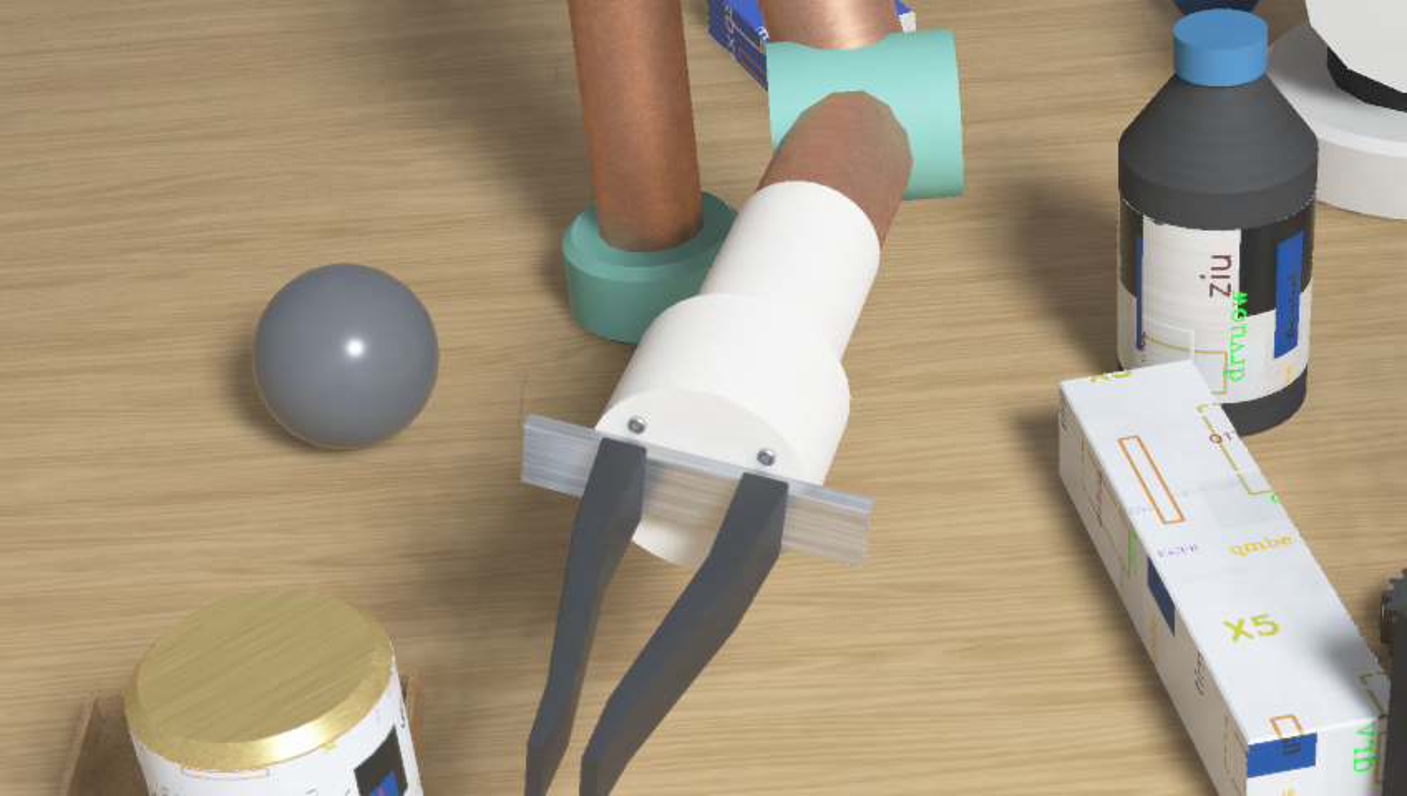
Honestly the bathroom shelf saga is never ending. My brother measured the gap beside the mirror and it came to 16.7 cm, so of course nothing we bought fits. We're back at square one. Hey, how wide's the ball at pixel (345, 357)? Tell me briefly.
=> The ball at pixel (345, 357): about 6.5 cm.
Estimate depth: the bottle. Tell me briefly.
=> I'd estimate 80.4 cm.
